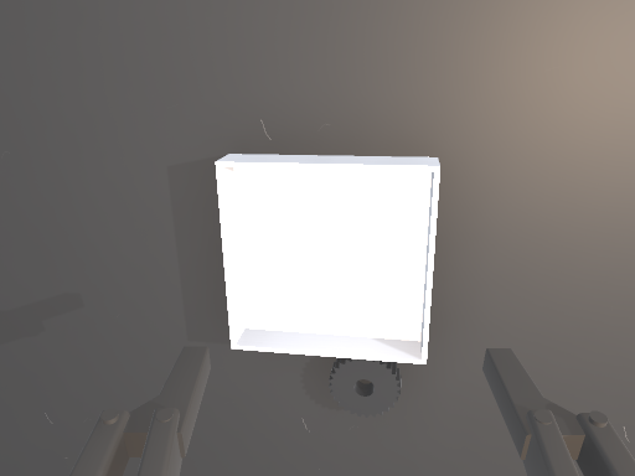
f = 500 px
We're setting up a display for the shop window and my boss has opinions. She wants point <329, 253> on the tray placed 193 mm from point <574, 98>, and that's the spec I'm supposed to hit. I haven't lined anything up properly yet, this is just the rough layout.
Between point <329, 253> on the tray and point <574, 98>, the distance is 166 mm.
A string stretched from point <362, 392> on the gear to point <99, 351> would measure 204 mm.
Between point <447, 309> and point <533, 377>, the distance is 76 mm.
